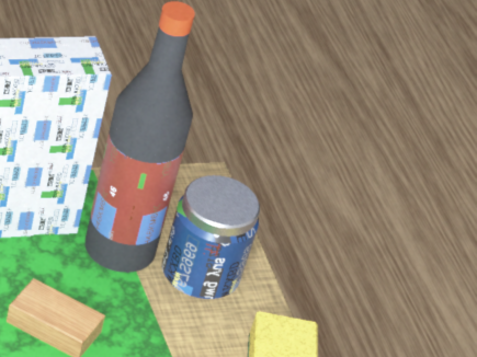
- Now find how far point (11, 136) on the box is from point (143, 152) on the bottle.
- 0.13 metres.
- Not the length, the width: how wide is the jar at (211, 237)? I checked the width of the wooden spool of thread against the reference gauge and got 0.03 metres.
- 0.08 metres.
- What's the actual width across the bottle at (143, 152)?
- 0.07 metres.
